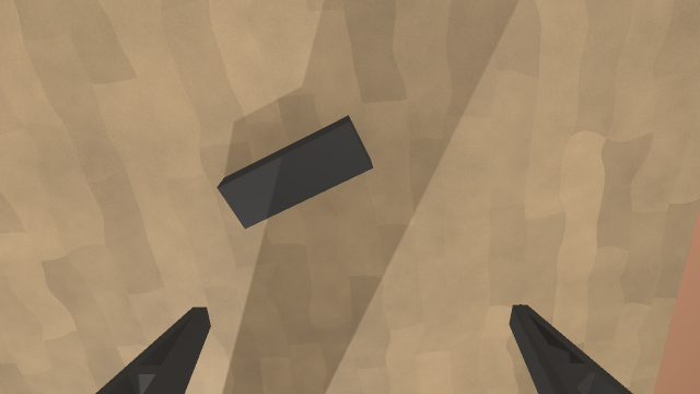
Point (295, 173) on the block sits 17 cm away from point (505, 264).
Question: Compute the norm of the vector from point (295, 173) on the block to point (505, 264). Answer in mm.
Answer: It comes to 170 millimeters.

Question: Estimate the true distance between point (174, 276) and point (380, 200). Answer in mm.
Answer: Straight line: 158 millimeters.

